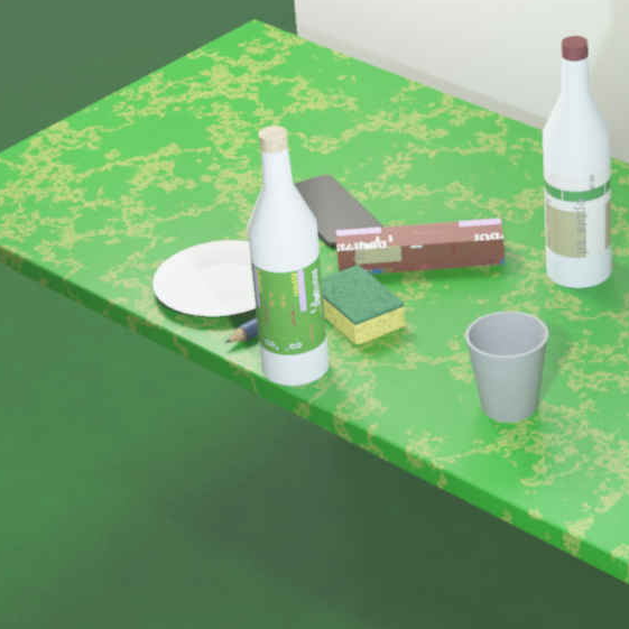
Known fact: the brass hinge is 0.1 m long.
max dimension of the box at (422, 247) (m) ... 0.2
